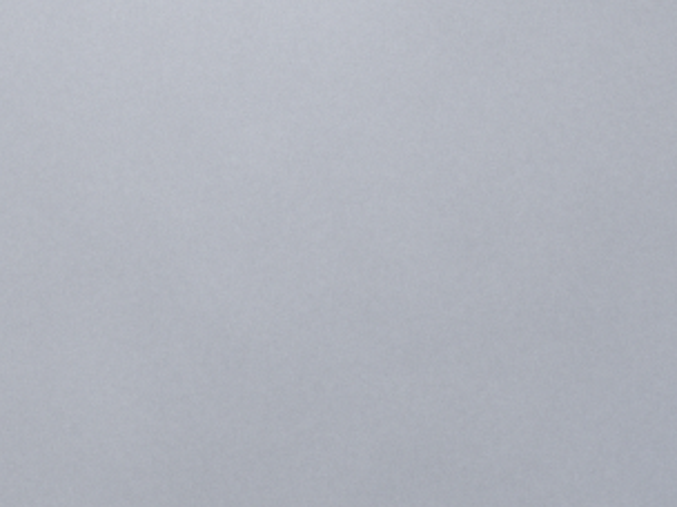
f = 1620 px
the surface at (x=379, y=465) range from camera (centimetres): 15.4
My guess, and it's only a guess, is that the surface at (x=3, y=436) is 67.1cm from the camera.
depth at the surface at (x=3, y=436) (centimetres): 15.8
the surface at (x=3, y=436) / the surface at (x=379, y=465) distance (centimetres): 3.7
